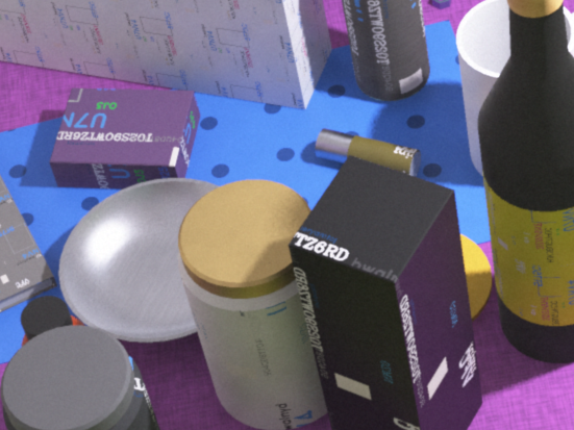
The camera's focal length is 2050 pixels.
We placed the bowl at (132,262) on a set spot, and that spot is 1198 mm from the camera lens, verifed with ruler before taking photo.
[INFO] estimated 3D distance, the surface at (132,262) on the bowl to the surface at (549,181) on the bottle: 299 mm
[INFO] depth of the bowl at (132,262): 1198 mm
